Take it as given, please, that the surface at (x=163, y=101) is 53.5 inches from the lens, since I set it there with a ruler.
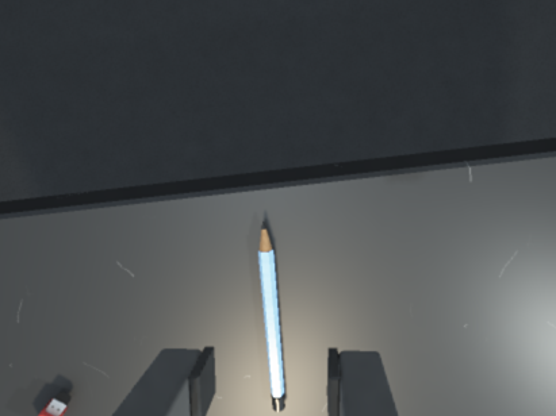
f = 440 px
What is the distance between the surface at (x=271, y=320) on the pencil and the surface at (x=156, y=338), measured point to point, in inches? I get 3.7 inches.
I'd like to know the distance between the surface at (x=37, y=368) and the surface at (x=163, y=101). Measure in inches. Straight line: 43.2 inches.
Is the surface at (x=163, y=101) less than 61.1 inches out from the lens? Yes
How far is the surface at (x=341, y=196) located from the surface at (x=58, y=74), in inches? Straight line: 52 inches.
